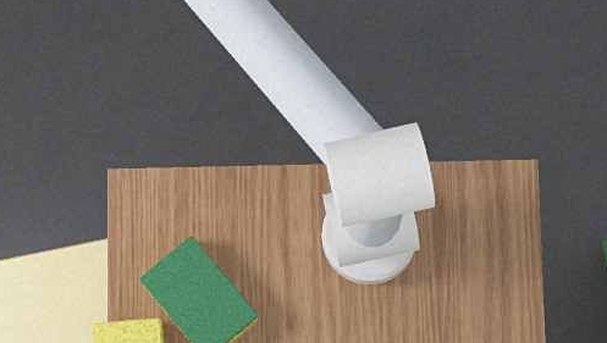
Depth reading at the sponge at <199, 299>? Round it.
6ft
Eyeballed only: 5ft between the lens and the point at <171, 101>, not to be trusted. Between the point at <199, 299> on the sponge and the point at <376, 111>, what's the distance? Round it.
3ft
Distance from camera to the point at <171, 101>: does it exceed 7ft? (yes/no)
yes
